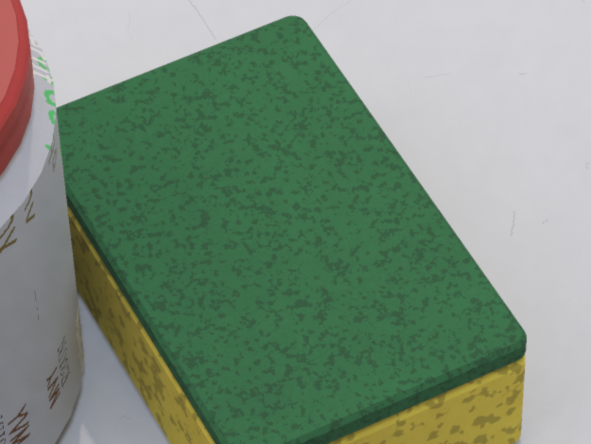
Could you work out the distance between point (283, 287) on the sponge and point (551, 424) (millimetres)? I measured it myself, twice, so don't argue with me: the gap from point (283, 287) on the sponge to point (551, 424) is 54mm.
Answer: 54mm
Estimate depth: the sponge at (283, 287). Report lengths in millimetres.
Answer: 549mm
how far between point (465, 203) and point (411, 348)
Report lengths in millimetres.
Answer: 62mm
